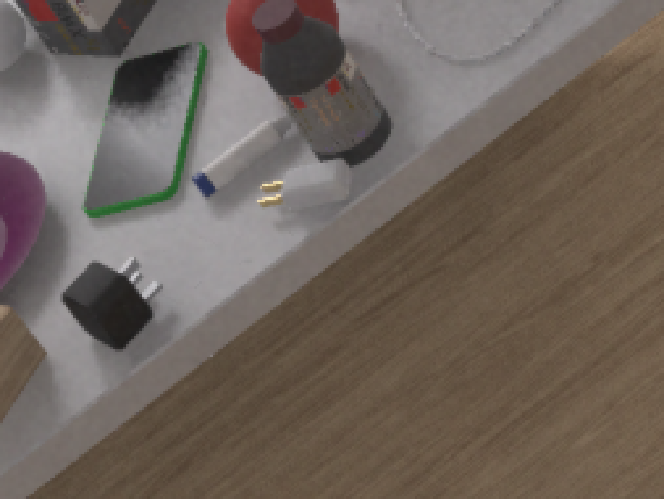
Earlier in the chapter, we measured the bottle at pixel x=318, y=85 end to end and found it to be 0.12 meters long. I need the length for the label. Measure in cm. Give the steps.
Physical size ≈ 12.0 cm (from the question)
No estimate is needed, so the answer is 12.0 cm.
